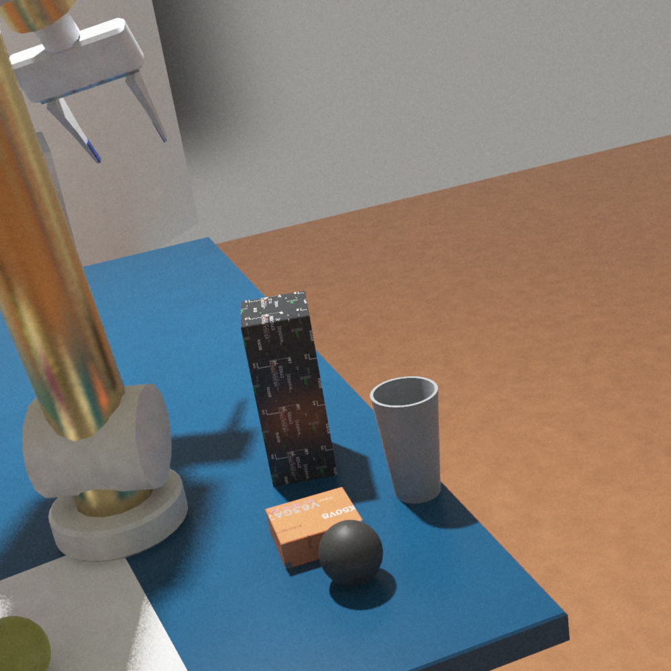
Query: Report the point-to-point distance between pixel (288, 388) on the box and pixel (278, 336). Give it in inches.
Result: 2.3 inches.
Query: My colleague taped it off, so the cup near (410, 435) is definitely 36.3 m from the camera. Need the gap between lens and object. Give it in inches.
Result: It looks closer to 36.3 inches, so I'd double-check that 36.3 m.
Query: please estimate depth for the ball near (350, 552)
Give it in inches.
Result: 32.4 inches.
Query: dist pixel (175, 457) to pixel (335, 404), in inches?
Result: 8 inches.
